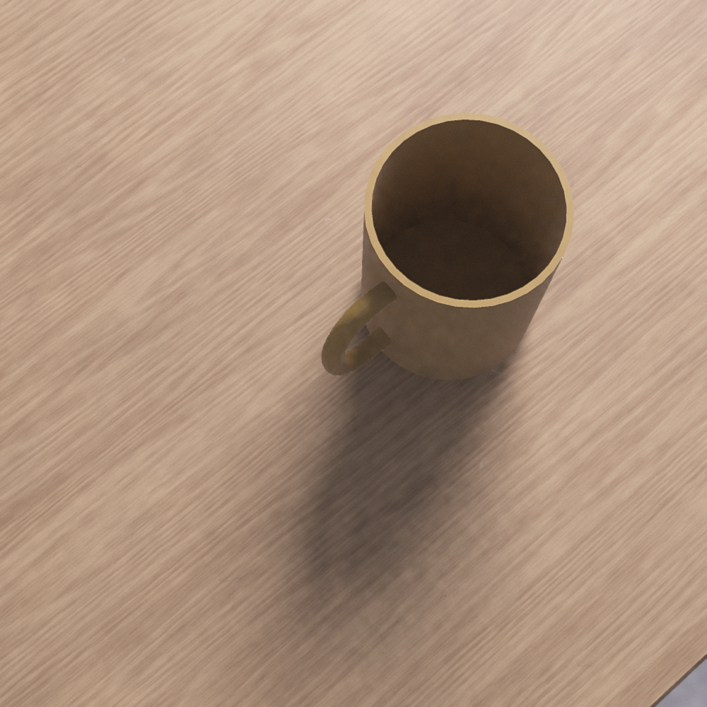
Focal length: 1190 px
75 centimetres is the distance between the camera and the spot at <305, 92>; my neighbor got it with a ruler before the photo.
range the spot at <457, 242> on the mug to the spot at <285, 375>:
13 centimetres
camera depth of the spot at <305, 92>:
75 centimetres
